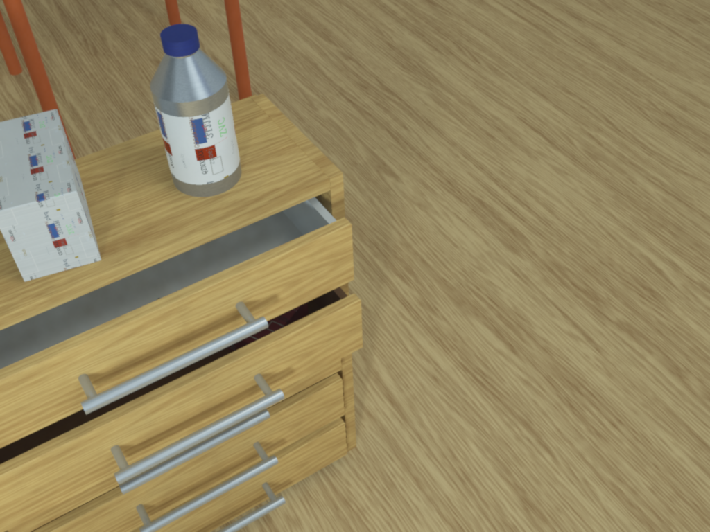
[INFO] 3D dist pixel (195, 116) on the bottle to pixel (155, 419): 27.3cm.
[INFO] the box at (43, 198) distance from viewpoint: 62.2cm.
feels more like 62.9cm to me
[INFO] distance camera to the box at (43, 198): 62.2cm.
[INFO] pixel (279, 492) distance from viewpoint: 102.9cm.
